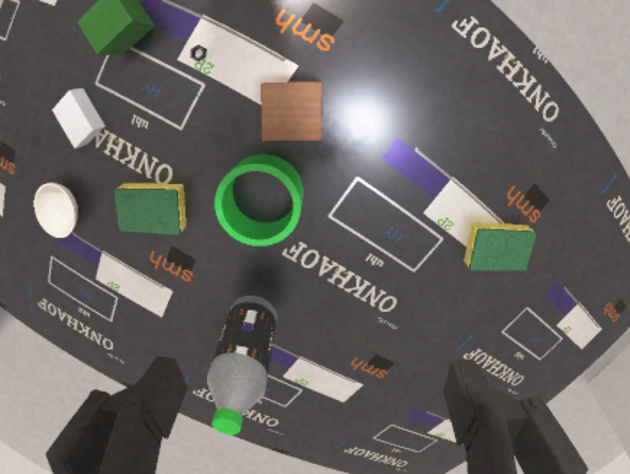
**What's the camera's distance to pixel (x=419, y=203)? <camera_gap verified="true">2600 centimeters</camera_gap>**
I think there's been a mix-up: it looks like 39.9 centimeters, not 2600 centimeters.

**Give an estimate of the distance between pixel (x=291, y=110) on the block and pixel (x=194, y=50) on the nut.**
The distance is about 14 centimeters.

